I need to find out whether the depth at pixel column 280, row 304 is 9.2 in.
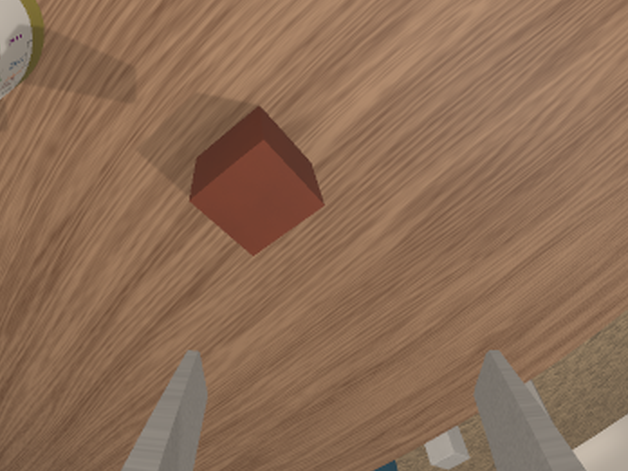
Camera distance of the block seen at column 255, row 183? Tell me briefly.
Roughly 7.6 in.
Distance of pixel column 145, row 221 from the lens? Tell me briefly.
Roughly 9.6 in.
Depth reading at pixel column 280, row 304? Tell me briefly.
11.8 in from the camera.
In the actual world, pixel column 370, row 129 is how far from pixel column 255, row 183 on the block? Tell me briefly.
Around 3 in.
